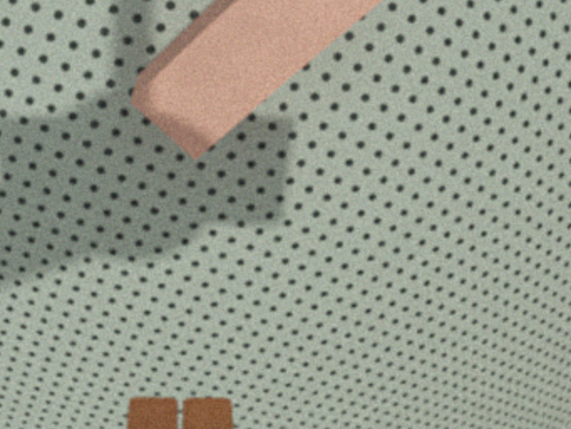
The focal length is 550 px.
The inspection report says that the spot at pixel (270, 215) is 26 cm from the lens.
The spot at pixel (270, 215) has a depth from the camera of 26 cm.
